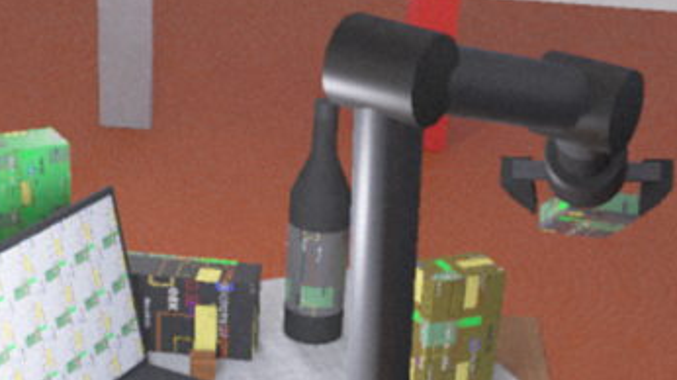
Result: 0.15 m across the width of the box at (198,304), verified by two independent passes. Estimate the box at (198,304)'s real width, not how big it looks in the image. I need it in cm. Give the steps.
True size = 15.0 cm (from the question)
No estimate is needed, so the answer is 15.0 cm.
